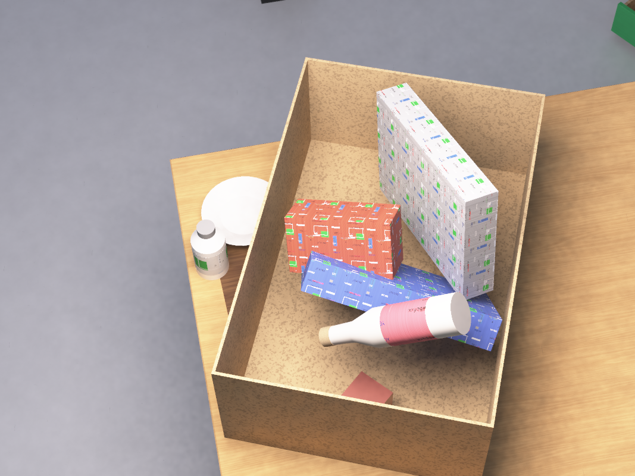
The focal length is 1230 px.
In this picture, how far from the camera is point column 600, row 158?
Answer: Depth: 2.19m.
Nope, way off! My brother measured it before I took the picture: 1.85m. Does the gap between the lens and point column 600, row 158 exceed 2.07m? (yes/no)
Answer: no
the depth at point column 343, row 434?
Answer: The camera is 1.52m from point column 343, row 434.
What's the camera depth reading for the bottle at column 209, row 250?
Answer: The camera is 1.69m from the bottle at column 209, row 250.
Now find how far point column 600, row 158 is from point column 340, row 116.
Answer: I get 0.4m.
